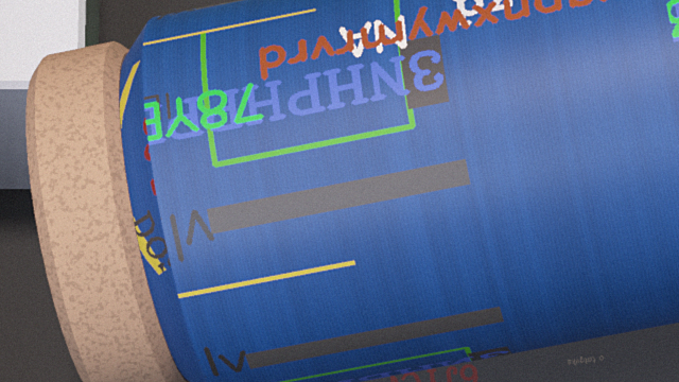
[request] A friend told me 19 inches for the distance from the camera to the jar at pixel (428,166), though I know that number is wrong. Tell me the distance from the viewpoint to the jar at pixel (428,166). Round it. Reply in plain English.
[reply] Close to 23 inches.
